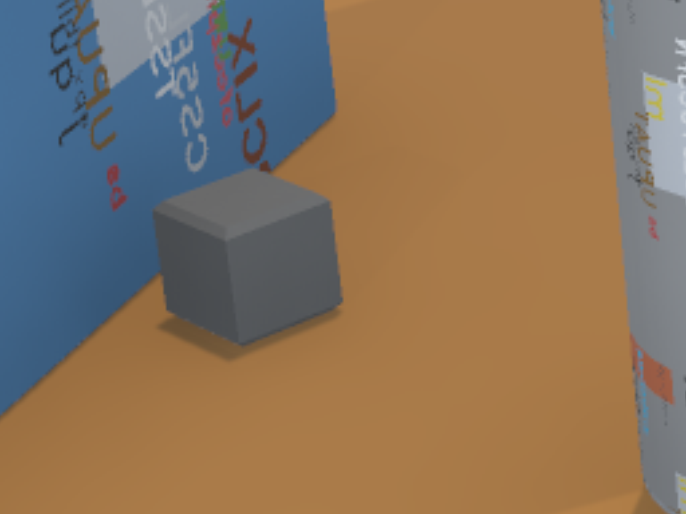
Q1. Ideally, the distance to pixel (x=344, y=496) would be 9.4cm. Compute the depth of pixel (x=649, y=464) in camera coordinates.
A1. 42.2cm

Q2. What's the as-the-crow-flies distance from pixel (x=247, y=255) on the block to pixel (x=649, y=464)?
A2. 8.5cm

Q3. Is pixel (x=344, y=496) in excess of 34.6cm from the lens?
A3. Yes

